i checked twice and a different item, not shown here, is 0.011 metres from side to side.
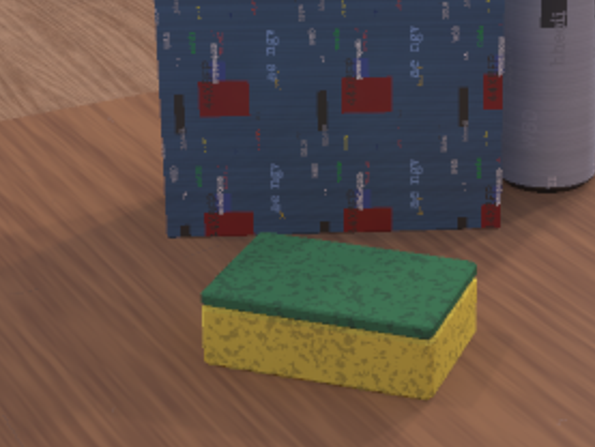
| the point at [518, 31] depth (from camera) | 0.91 metres |
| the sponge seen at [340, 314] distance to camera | 0.75 metres |
